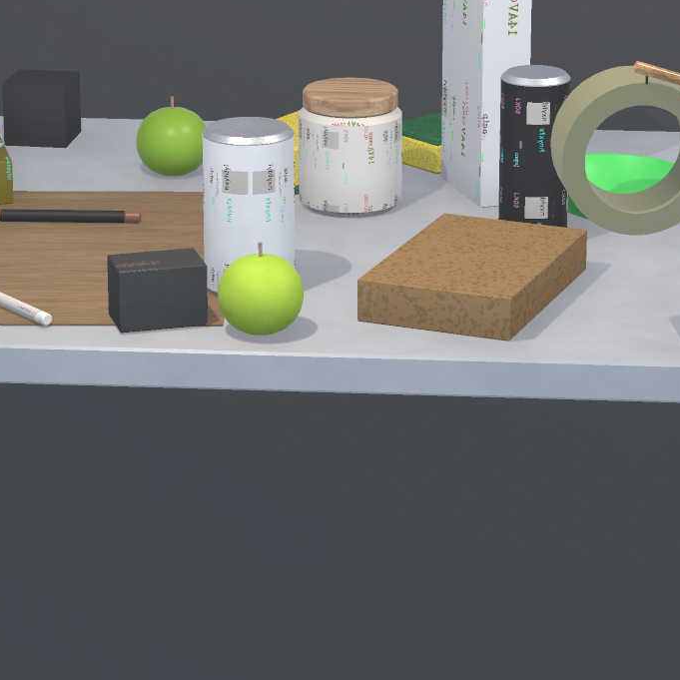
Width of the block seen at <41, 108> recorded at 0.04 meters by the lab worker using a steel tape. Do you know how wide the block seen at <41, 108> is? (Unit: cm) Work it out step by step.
True size ≈ 4.0 cm (as stated)
There's nothing to calculate: the width is 4.0 cm.
